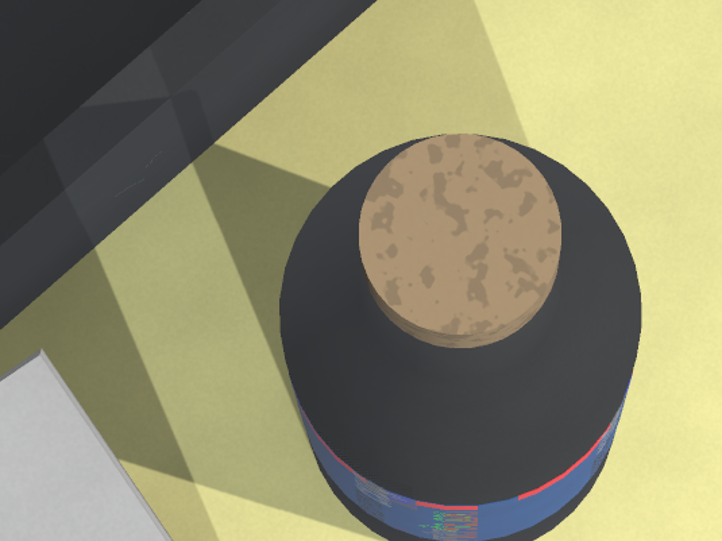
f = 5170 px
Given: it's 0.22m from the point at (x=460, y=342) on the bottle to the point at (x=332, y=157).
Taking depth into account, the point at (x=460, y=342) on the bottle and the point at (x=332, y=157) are 0.22m apart.
